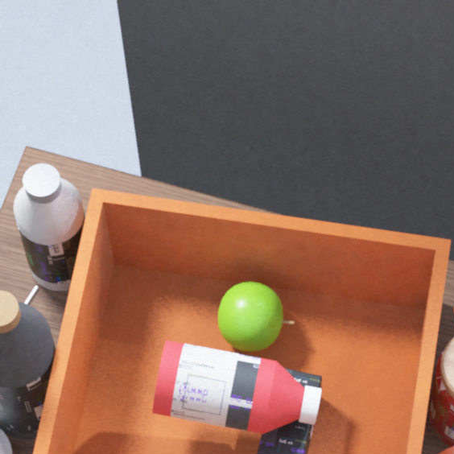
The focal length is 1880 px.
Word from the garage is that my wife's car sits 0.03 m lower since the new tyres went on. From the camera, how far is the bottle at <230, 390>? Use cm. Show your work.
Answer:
Real size ≈ 5.9 cm
Opposite edges: (231, 427), (244, 355)
Apparent size = √((244 − 231)² + (427 − 355)²) = 73 px
Depth = focal length × real size / apparent size = 1880 × 5.9 / 73 = 151.9 cm
